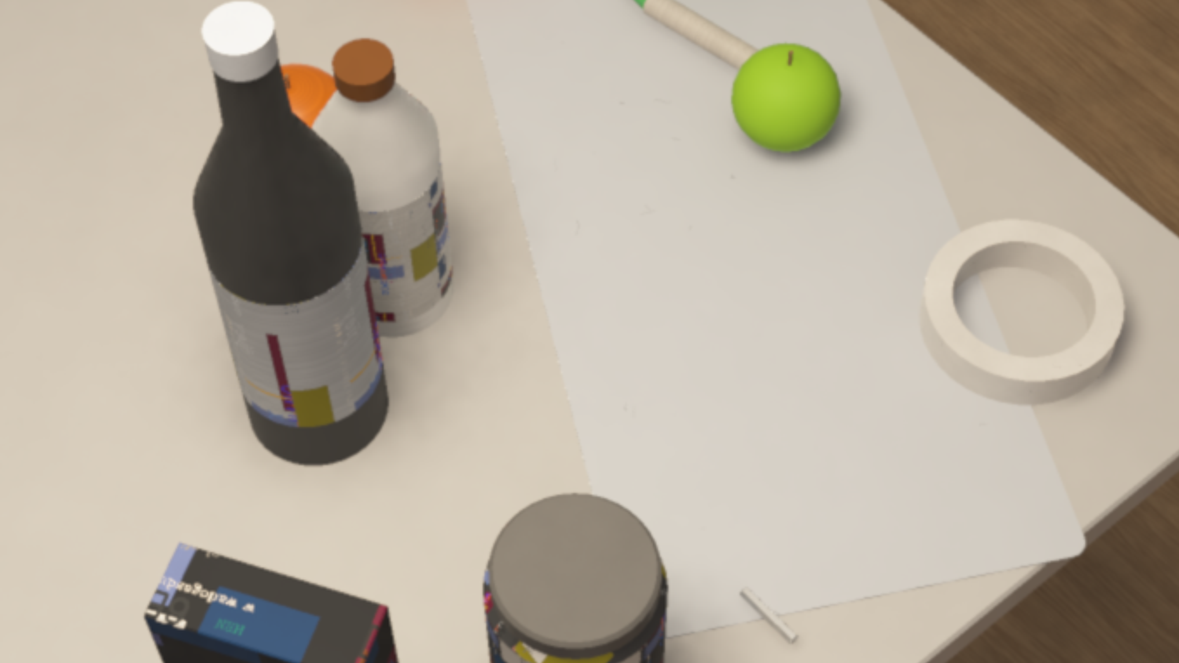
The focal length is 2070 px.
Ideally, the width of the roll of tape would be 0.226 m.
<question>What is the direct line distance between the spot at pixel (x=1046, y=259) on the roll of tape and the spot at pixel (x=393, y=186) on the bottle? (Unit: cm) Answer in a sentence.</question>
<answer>The 3D distance between the spot at pixel (x=1046, y=259) on the roll of tape and the spot at pixel (x=393, y=186) on the bottle comes to 37 cm.</answer>
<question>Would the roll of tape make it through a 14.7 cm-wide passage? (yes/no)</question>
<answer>yes</answer>
